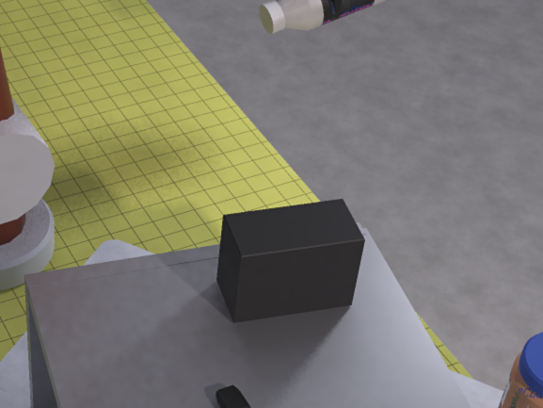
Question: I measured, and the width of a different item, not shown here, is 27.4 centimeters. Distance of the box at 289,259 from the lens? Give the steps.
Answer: Real size ≈ 11.1 cm
Edge pixels: (218, 270), (362, 250)
Apparent size = √((362 − 218)² + (270 − 250)²) = 145 px
Focal length ≈ 1240 px
Depth = focal length × real size ÷ apparent size = 1240 × 11.1 ÷ 145 = 94.9 cm
